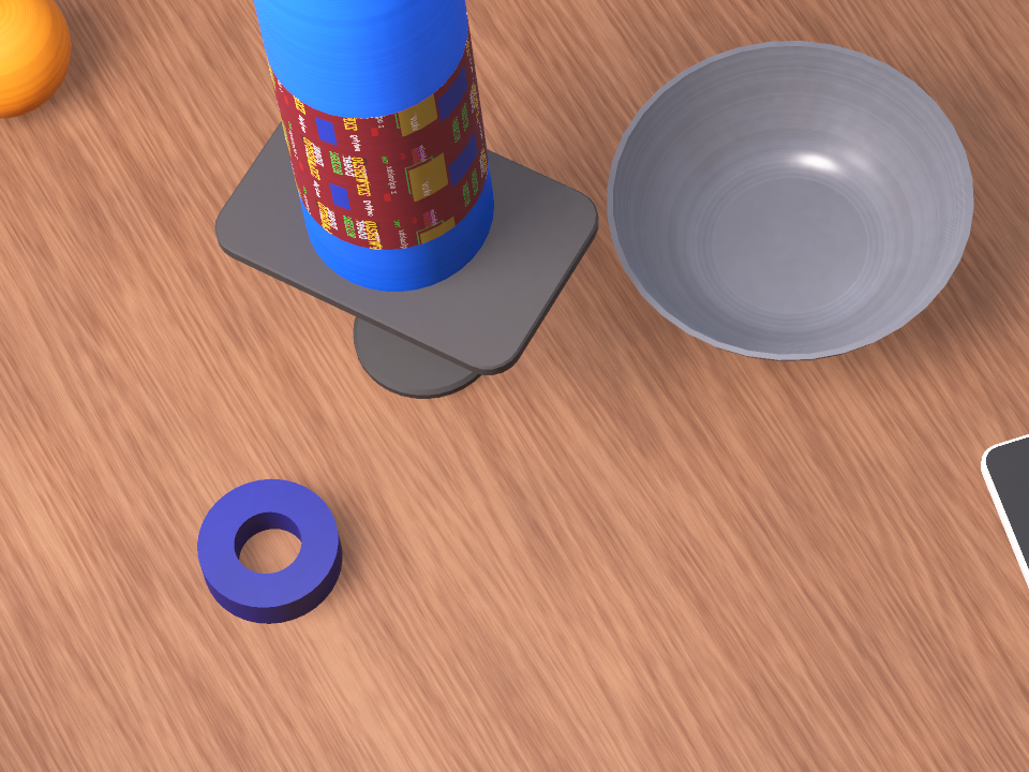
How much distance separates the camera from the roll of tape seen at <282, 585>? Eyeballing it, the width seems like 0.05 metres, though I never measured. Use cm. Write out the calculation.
True span: about 6.6 cm
Opposite edges: (201, 568), (338, 534)
Span in pixels = sqrt((338 - 201)^2 + (568 - 534)^2) = 141 px
Focal length: about 4000 px
Depth = focal length * true span / span in pixels = 4000 * 6.6 / 141 = 187.2 cm
